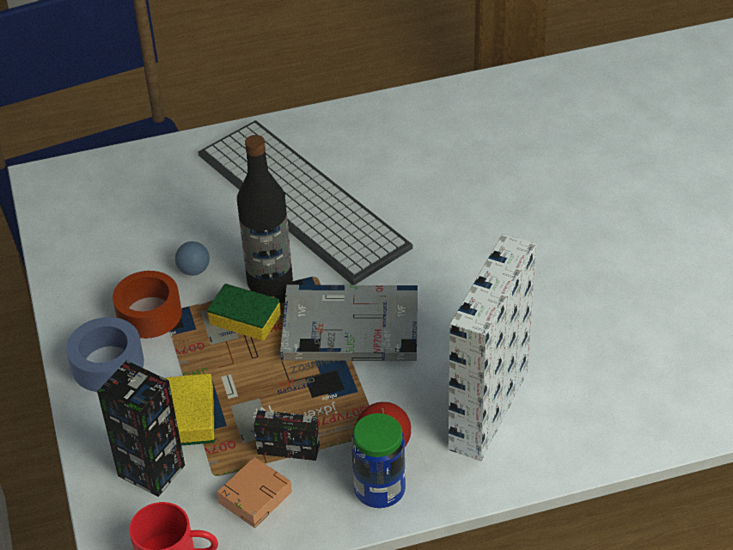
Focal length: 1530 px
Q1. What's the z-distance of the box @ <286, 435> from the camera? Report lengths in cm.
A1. around 222 centimetres

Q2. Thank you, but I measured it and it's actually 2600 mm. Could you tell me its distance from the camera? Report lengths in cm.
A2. 260 centimetres

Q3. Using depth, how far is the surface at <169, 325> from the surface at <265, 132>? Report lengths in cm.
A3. around 56 centimetres

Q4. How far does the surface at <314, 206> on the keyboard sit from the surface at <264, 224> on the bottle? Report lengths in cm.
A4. around 30 centimetres

